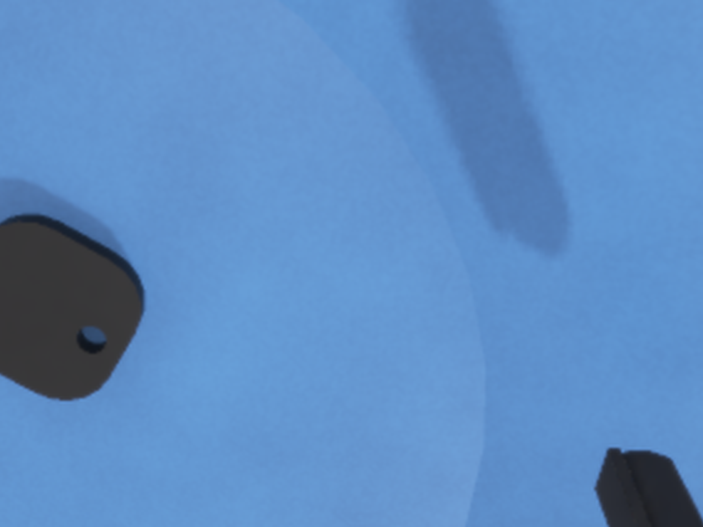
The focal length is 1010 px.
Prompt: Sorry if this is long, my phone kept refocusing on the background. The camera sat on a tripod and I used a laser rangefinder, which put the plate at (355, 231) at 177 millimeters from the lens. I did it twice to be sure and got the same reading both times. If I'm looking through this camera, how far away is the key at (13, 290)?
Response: The depth is 176 millimeters.

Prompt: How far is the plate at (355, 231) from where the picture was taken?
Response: Based on your figure, 177 millimeters.

